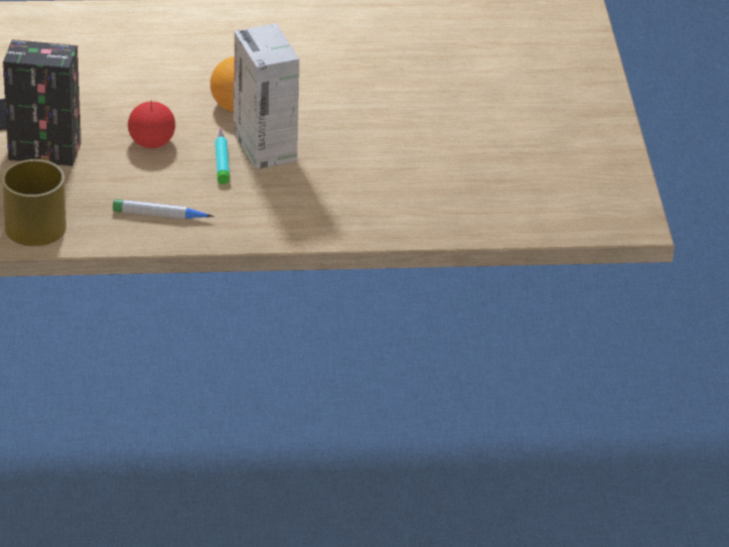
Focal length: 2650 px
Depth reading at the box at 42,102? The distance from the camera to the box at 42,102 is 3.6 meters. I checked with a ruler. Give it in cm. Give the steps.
Distance ≈ 360.0 cm (from the question)
No estimate is needed, so the answer is 360.0 cm.
